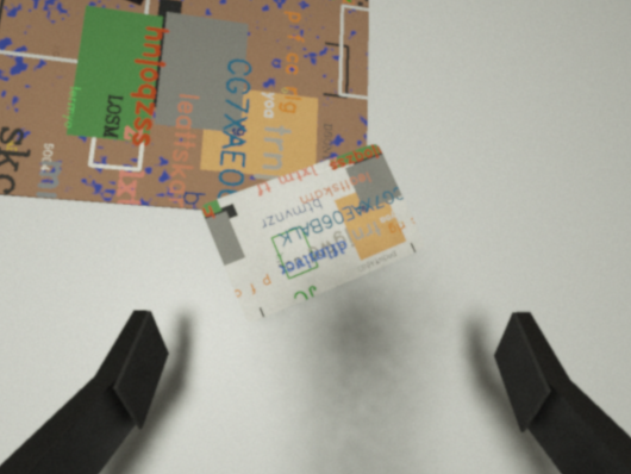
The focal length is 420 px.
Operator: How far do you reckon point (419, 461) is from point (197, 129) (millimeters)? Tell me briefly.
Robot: Estimated: 171 millimetres.
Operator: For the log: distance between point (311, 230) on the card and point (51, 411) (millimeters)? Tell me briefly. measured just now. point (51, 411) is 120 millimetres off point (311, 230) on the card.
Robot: No need to estimate: it's 120 millimetres.
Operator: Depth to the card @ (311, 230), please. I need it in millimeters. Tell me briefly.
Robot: 180 millimetres from the camera.
